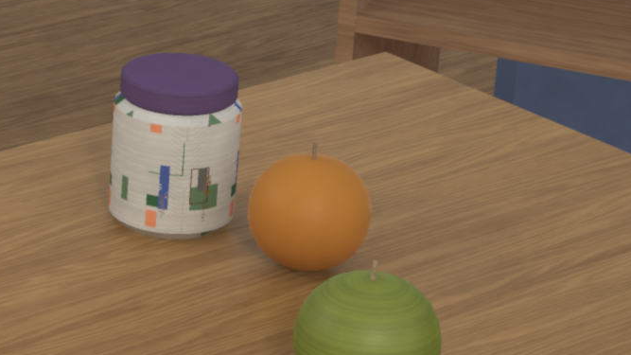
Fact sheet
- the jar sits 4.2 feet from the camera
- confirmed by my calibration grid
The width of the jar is 0.2 feet.
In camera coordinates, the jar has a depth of 4.2 feet.
